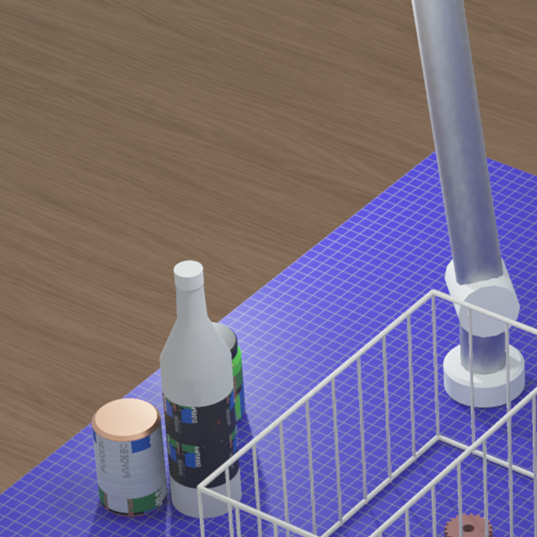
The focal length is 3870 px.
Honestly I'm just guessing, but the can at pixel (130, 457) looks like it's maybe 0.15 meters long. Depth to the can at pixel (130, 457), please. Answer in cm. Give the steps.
True span: about 12.6 cm
Opposite edges: (124, 399), (135, 515)
Span in pixels = sqrt((135 - 124)^2 + (515 - 399)^2) = 117 px
Distance from the camera = focal length * true span / span in pixels = 3870 * 12.6 / 117 = 416.8 cm
